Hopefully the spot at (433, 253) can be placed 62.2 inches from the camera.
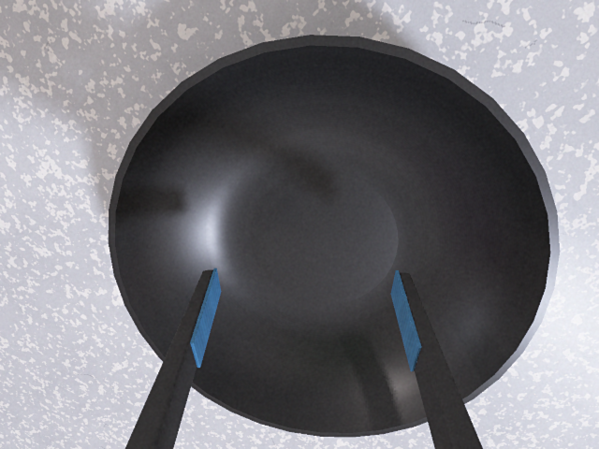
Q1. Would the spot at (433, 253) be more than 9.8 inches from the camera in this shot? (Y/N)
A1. N

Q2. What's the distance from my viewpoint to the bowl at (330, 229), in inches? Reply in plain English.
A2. About 6.9 inches.

